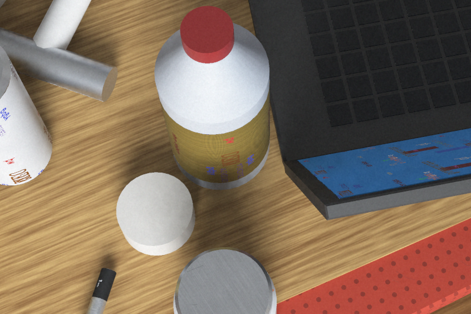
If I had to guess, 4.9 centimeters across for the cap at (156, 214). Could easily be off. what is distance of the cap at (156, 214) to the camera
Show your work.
Physical size ≈ 5.1 cm
Opposite edges: (122, 230), (190, 196)
Size in the image = sqrt((190 - 122)^2 + (230 - 196)^2) = 76 px
Focal length ≈ 1000 px
Distance from the camera = focal length * physical size / size in the image = 1000 * 5.1 / 76 = 67.1 cm
